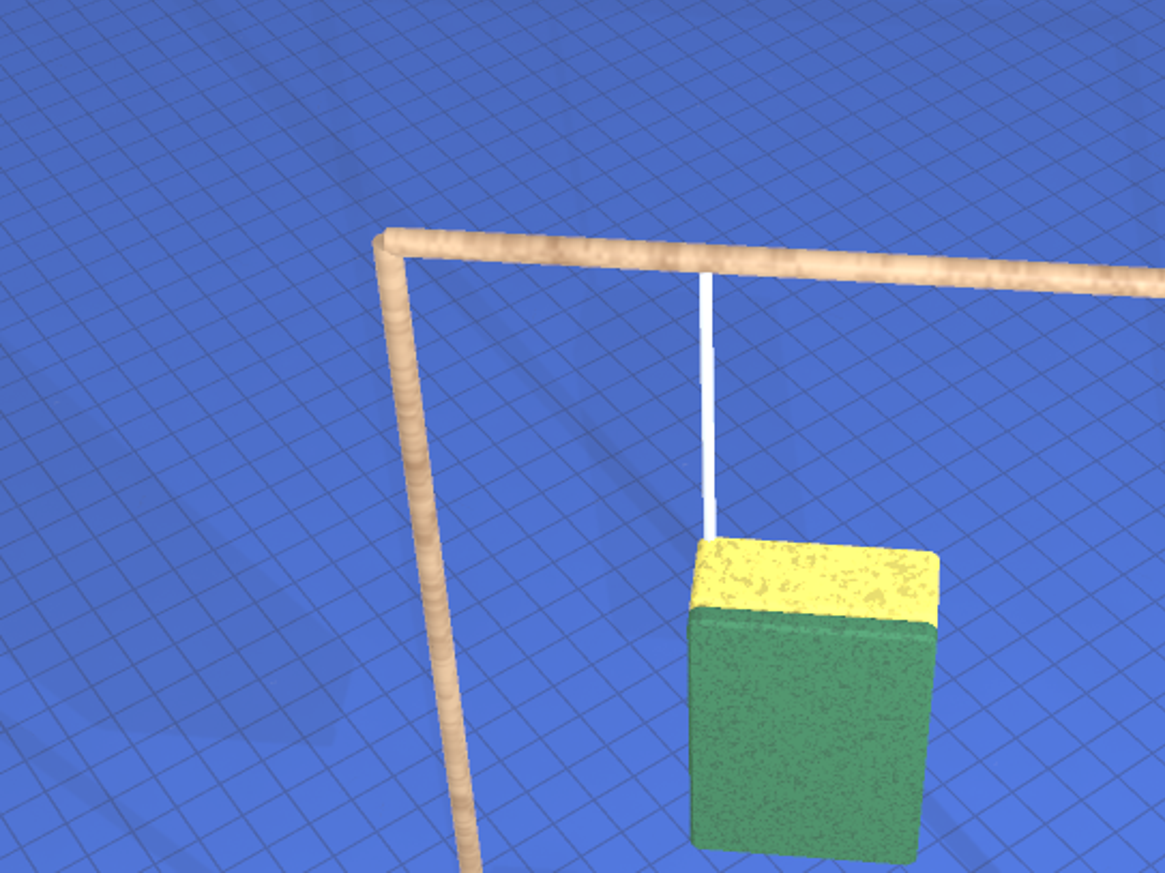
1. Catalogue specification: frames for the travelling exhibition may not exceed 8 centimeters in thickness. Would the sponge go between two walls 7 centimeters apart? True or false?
true
